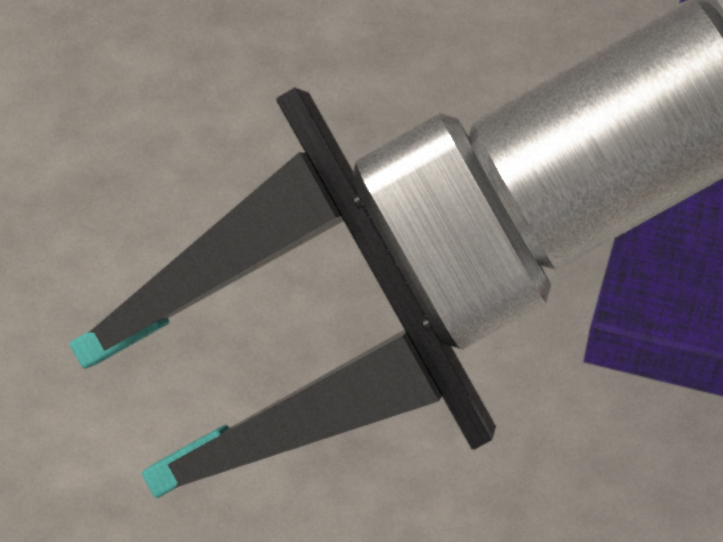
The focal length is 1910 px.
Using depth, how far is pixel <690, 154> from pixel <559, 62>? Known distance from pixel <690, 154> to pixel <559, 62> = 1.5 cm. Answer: It looks closer to 157.1 cm, so I'd double-check that 1.5 cm.
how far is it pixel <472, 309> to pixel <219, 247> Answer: roughly 6.3 cm
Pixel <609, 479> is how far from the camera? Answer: It's about 164.2 cm away.
